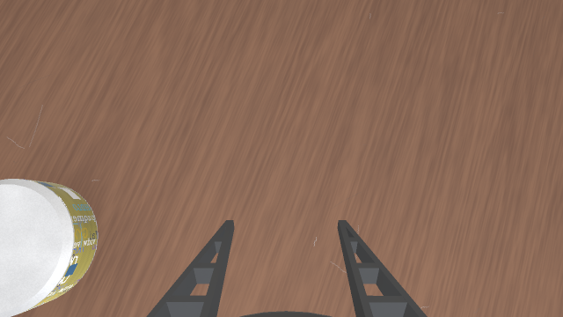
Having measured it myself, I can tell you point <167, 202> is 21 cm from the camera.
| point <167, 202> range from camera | 21 cm |
